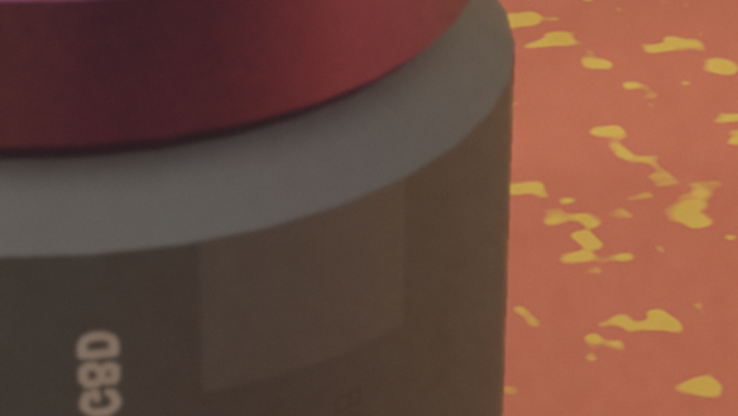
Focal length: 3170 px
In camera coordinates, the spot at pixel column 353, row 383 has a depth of 23.6 cm.
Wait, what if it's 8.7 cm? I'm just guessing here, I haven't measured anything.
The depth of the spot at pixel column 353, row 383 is 23.6 cm.
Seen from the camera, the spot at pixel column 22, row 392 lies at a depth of 22.6 cm.
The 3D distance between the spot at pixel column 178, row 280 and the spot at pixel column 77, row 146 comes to 1.2 cm.
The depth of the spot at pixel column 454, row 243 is 24.1 cm.
